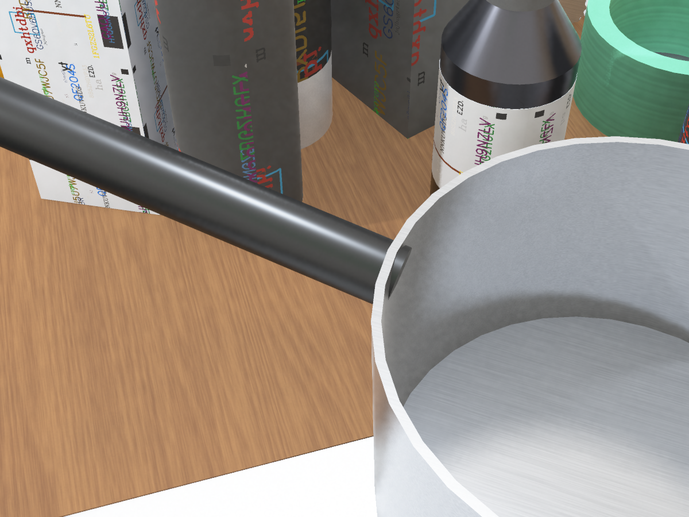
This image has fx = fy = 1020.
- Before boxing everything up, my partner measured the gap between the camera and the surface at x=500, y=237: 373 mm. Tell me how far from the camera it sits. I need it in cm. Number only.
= 37.3
